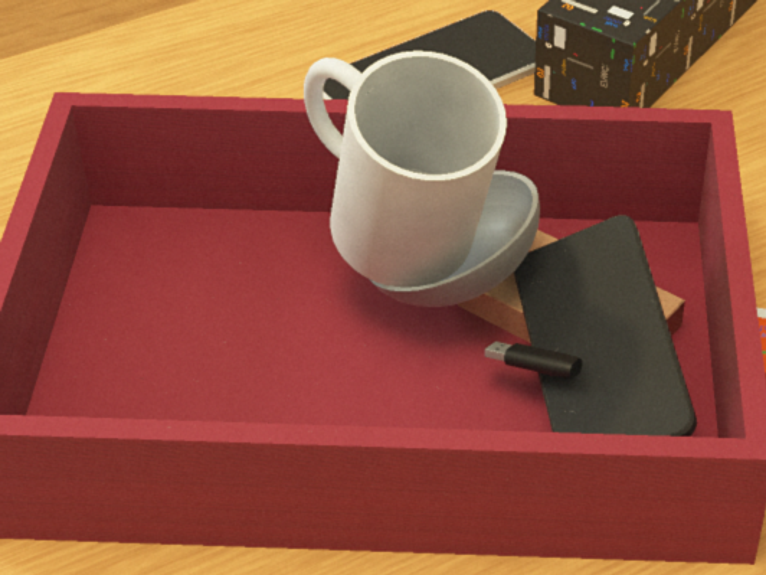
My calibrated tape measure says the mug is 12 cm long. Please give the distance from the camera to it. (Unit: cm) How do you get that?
Physical span = 12.0 cm (from the question)
Opposite edges: (401, 54), (418, 285)
Span in the image = √((418 − 401)² + (285 − 54)²) = 232 px
Focal length ≈ 1670 px
Distance = focal length × physical span ÷ span in the image = 1670 × 12.0 ÷ 232 = 86.4 cm
